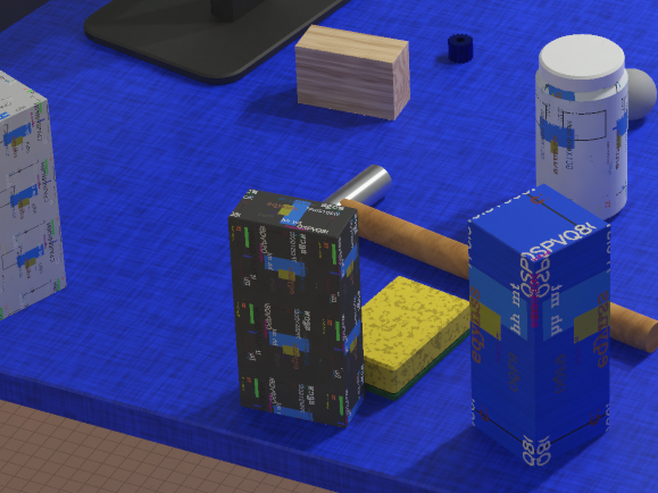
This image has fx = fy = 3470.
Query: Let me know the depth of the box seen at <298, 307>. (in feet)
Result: 8.2
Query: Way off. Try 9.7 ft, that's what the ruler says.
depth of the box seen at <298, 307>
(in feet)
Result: 9.7
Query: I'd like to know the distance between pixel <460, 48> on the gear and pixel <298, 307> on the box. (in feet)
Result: 2
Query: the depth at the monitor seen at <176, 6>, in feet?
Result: 11.8
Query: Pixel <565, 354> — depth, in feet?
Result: 9.6
